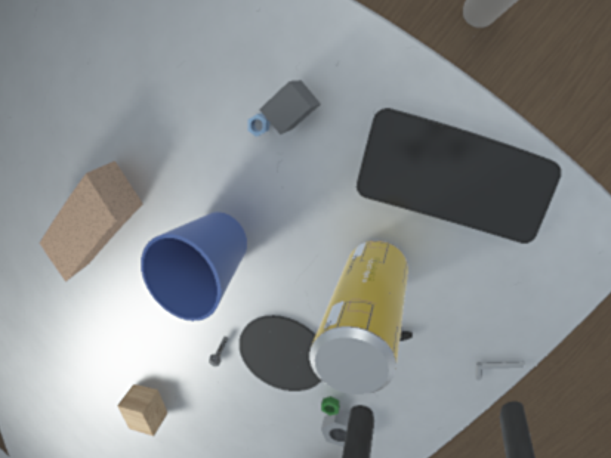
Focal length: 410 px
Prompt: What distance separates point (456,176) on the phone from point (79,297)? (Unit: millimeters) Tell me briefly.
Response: Somewhere around 470 millimeters.

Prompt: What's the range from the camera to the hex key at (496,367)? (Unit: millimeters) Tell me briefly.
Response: Around 350 millimeters.

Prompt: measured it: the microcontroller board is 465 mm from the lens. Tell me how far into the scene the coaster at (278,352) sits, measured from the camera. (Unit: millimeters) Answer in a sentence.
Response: The coaster at (278,352) sits about 415 millimeters away.

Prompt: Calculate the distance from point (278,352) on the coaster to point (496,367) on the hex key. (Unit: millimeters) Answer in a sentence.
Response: It's about 221 millimeters.

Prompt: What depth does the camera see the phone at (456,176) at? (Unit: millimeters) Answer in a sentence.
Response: It's roughly 297 millimeters from the lens.

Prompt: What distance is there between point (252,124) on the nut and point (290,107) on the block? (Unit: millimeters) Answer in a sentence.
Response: The distance is about 50 millimeters.

